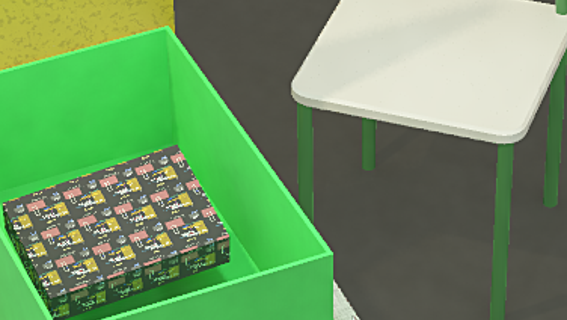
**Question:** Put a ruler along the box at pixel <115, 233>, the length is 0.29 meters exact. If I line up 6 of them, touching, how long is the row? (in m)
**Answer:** 1.74 meters.

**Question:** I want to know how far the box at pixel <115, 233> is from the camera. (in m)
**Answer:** ~3.71 meters.

